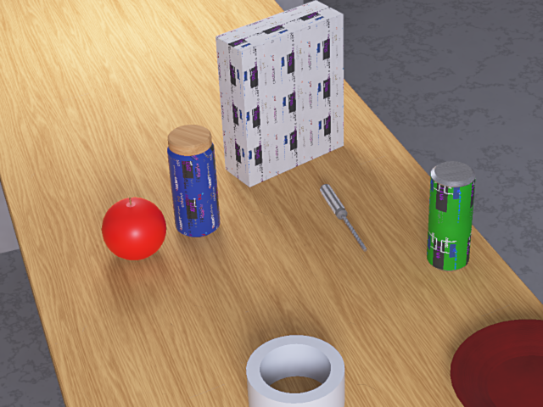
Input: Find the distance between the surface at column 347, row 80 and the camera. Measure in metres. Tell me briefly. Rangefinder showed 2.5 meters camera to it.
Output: The camera sees the surface at column 347, row 80 at a depth of 2.5 meters.
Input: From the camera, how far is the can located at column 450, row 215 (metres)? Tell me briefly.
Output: The distance between the lens and the can located at column 450, row 215 is 1.02 meters.
